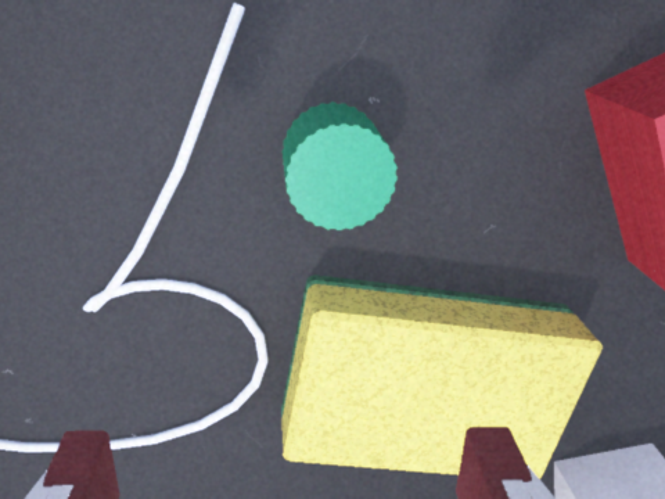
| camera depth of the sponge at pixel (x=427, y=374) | 8.5 inches |
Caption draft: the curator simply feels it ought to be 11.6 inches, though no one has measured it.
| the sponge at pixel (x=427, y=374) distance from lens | 8.5 inches |
